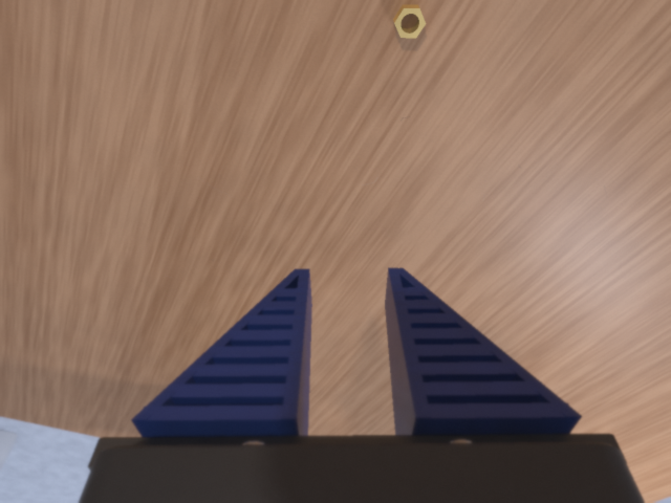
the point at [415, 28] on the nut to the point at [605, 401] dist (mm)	316
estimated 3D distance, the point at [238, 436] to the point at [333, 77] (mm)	140
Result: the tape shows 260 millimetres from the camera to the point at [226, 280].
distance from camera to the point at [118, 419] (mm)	377
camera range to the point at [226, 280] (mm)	260
